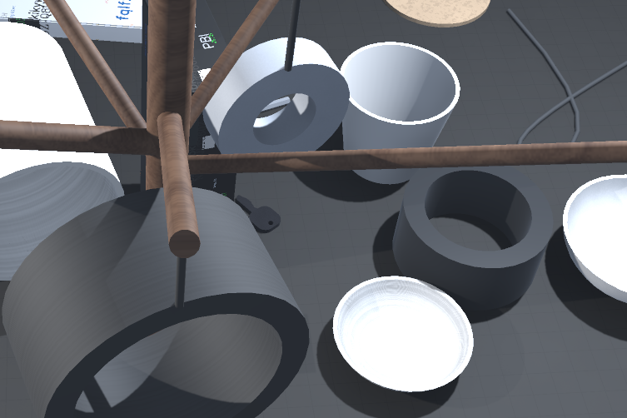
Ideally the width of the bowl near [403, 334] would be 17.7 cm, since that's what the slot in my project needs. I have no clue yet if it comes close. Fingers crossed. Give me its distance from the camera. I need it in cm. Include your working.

Physical size ≈ 9.3 cm
Opposite edges: (334, 334), (472, 334)
Size in pixels = 472 − 334 = 138 px
Focal length ≈ 1230 px
Depth = focal length × physical size / size in pixels = 1230 × 9.3 / 138 = 82.9 cm
